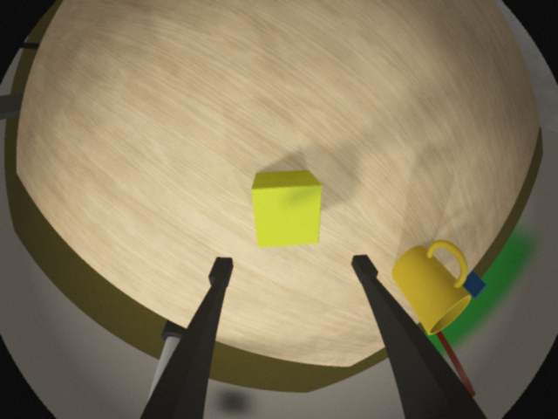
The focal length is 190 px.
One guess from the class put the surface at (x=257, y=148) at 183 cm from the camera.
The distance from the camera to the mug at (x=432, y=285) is 16.1 cm.
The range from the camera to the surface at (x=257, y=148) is 16.1 cm.
